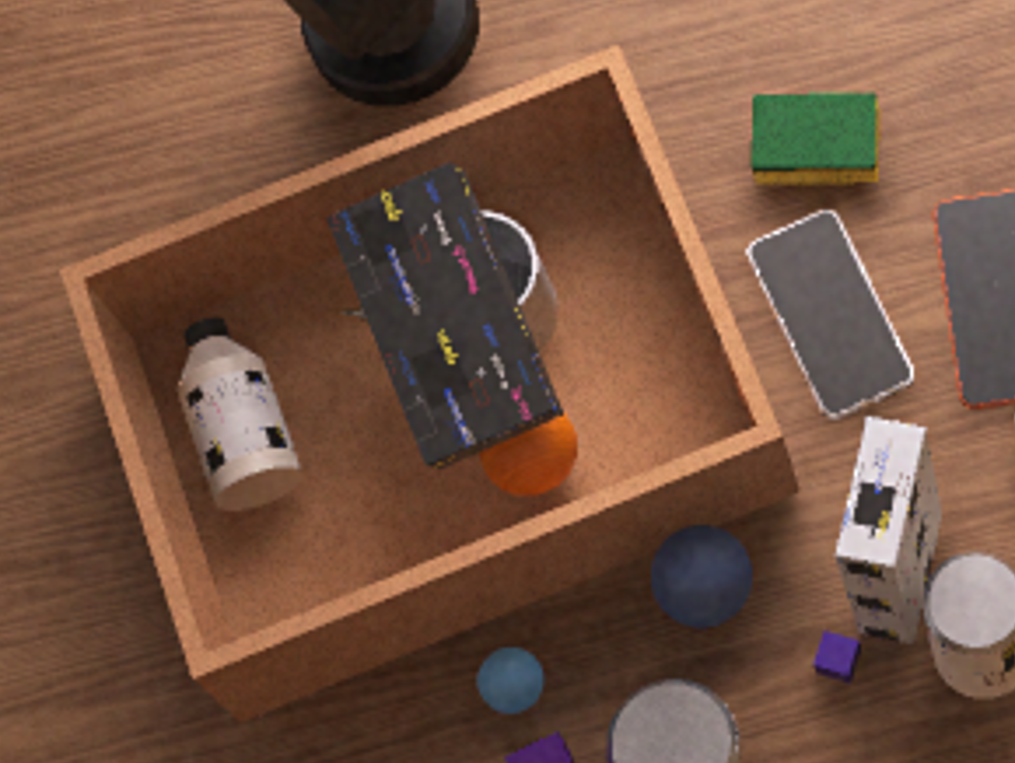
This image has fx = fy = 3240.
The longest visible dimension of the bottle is 0.4 ft.
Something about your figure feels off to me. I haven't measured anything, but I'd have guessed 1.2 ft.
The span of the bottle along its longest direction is 0.4 ft.
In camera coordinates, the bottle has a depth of 7.1 ft.
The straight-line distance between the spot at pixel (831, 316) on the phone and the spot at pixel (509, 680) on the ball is 1.1 ft.
